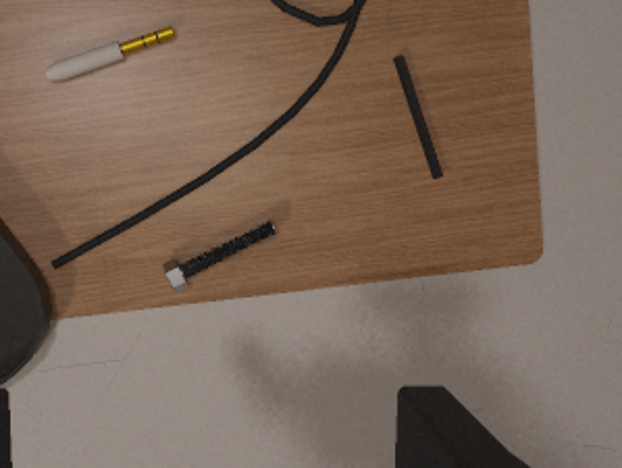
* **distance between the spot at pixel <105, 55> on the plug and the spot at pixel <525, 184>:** 23.9 centimetres.
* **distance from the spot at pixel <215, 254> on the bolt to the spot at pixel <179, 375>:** 7.5 centimetres.
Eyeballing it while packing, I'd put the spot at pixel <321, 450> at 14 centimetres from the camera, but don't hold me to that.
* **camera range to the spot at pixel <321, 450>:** 44.5 centimetres.
